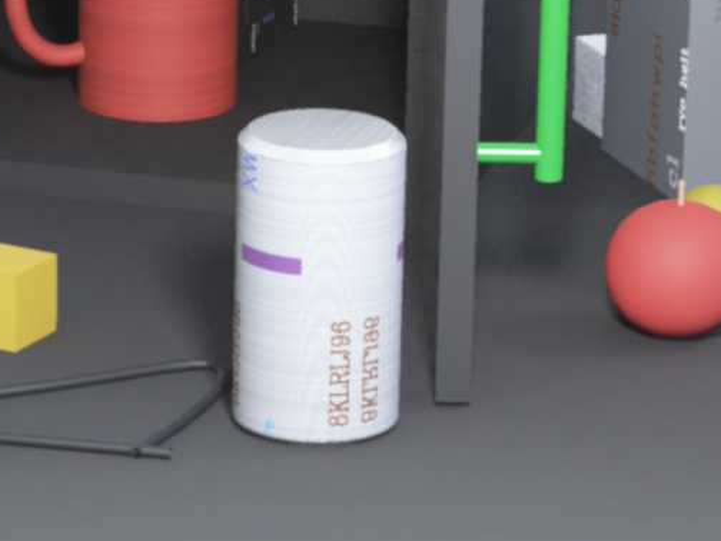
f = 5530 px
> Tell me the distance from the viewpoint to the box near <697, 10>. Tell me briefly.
The camera is 2.46 m from the box near <697, 10>.
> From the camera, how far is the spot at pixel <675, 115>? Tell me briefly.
Its depth is about 2.49 m.
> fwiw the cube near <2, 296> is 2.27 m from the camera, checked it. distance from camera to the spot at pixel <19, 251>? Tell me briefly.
Depth: 2.29 m.
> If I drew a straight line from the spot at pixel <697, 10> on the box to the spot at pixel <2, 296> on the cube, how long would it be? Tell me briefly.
I get 0.37 m.
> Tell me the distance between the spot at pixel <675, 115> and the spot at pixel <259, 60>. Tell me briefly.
Straight line: 0.25 m.
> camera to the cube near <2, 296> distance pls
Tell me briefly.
The stated value is 2.27 m.
